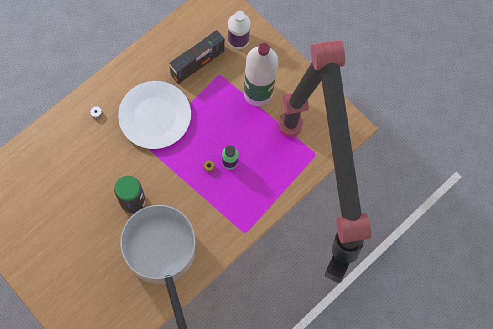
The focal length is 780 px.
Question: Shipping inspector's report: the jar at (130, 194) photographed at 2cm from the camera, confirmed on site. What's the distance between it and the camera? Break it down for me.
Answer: 2cm can't be right, so I'll go by the picture.
Actual span ~ 7.0 cm
Opposite edges: (118, 199), (142, 188)
Apparent span = sqrt((142 - 118)**2 + (199 - 188)**2) = 26 px
Distance = focal length * actual span / apparent span = 780 * 7.0 / 26 = 210.0 cm
